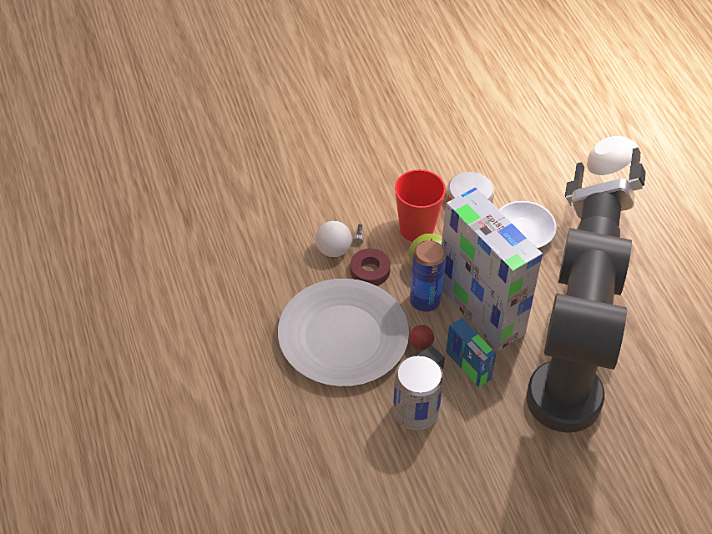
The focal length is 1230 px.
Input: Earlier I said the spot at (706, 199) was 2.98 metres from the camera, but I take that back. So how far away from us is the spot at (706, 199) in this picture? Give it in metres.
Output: about 2.25 metres
